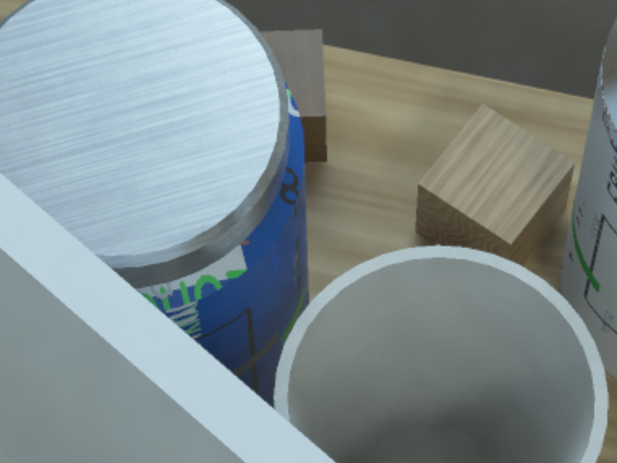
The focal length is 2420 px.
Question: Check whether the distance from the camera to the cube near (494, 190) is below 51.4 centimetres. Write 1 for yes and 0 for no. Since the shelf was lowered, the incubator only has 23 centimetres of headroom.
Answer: 0.

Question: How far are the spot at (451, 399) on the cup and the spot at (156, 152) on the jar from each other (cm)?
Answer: 12.5

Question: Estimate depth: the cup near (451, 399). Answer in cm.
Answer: 61.2

